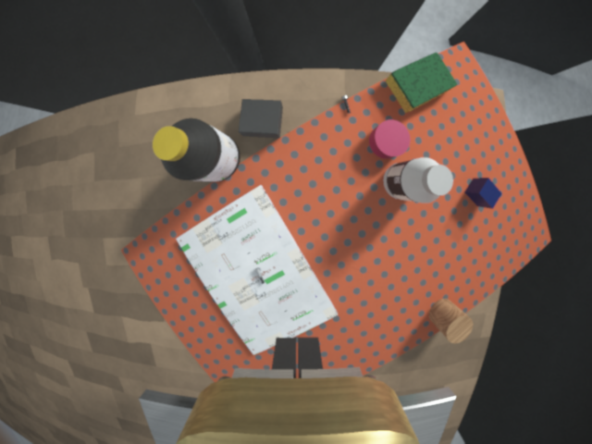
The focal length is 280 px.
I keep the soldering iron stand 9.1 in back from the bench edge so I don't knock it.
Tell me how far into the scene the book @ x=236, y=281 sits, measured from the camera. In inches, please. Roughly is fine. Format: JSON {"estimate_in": 15}
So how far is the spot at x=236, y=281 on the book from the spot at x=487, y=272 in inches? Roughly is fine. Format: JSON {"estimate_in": 16}
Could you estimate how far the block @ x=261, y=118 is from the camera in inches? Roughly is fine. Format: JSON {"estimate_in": 13}
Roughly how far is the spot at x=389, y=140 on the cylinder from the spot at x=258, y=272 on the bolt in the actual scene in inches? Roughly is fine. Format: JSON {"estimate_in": 10}
